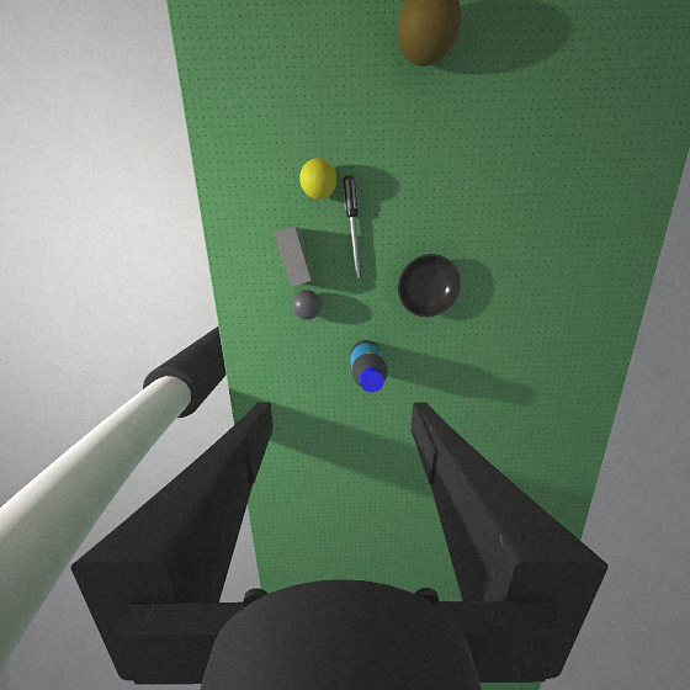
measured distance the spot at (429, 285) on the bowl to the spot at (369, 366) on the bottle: 15.7 cm.
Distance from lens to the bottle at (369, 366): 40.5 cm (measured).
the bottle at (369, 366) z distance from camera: 40.5 cm.
